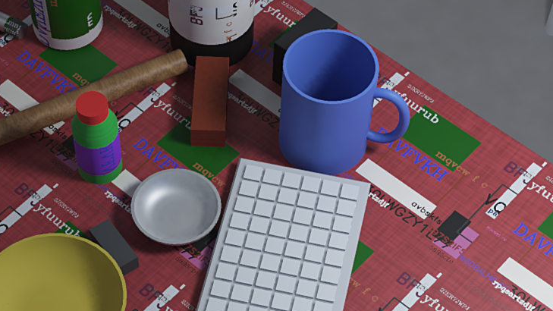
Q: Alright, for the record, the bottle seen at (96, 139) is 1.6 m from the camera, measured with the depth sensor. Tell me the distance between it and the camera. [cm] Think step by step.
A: Distance ≈ 160.0 cm (as stated)
Answer: 160.0 cm
